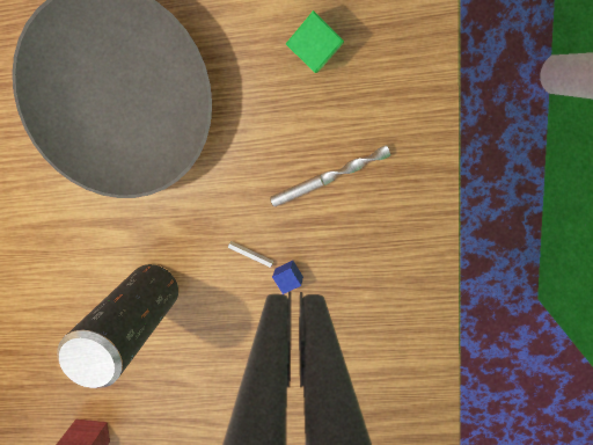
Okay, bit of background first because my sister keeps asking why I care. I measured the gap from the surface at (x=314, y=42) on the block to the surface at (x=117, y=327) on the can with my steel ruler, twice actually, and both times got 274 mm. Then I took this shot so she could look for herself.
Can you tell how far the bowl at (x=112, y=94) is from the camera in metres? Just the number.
0.417
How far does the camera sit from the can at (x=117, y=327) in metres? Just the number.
0.366
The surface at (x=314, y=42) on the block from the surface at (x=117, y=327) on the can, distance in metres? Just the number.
0.274
